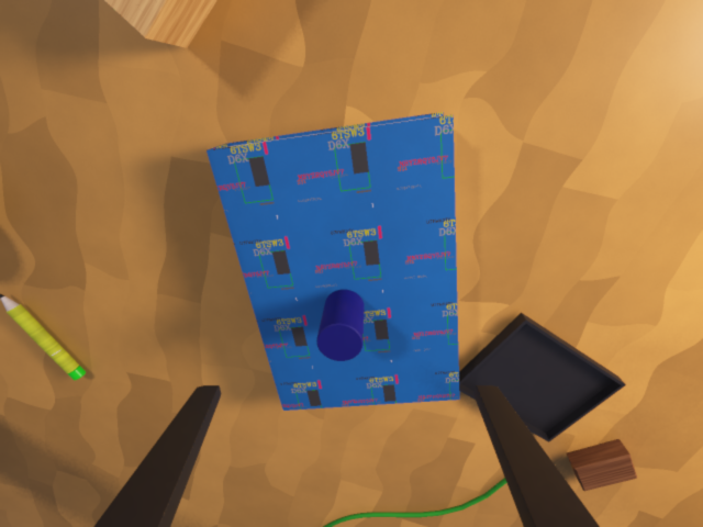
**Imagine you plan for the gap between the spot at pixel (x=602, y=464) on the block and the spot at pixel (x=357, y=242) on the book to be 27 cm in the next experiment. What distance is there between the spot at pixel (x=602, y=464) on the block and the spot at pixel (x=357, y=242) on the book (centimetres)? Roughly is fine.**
30 cm

